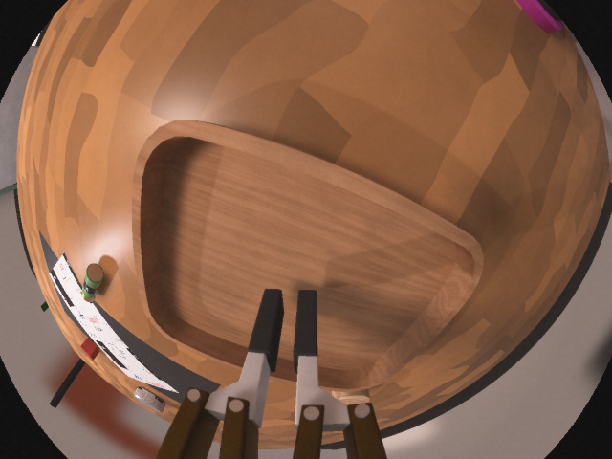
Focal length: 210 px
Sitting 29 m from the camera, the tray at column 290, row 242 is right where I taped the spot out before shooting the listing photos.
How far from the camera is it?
That 29 m doesn't fit this picture. I'd estimate 0.107 m.

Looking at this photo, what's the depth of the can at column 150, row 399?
About 0.262 m.

